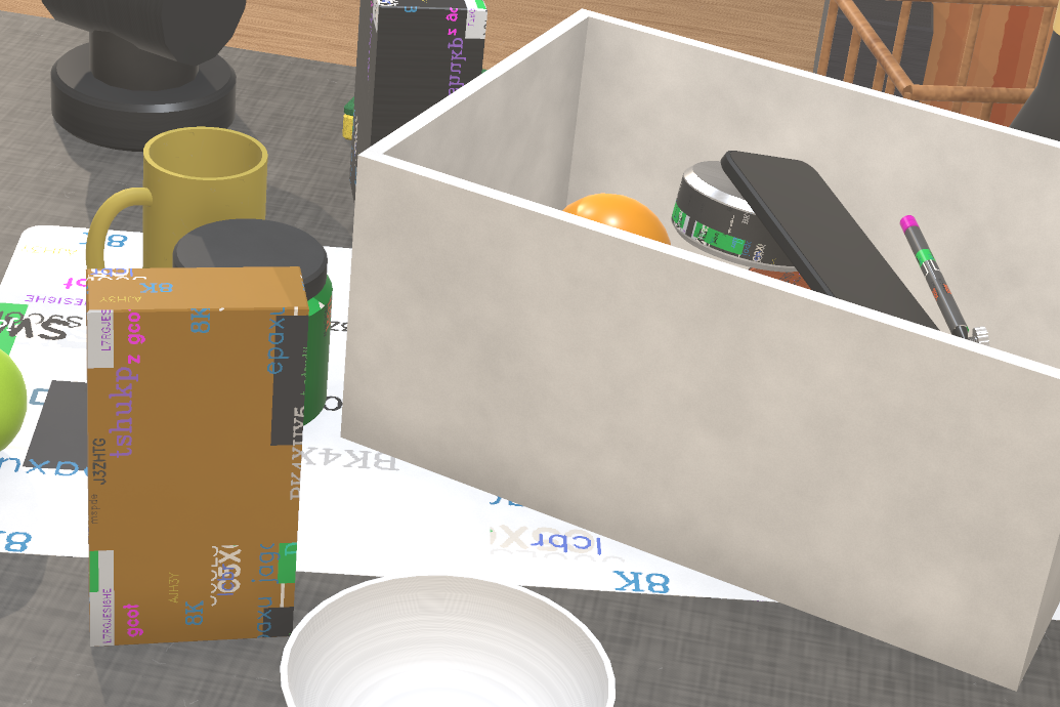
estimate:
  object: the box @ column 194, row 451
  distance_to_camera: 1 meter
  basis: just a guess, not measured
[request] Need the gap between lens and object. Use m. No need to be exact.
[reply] The box @ column 194, row 451 sits 0.91 meters from the camera.
